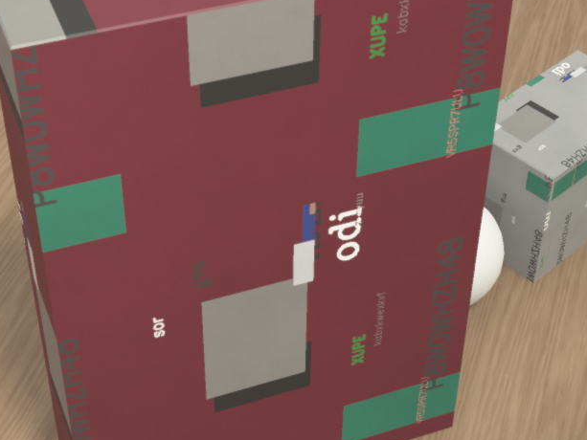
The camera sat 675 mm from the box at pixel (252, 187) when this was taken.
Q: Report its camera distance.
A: Depth: 675 mm.
